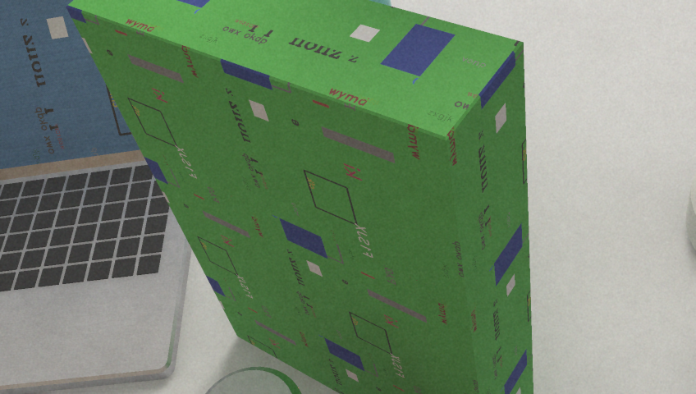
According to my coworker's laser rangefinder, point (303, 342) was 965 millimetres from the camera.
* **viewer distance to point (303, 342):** 965 millimetres
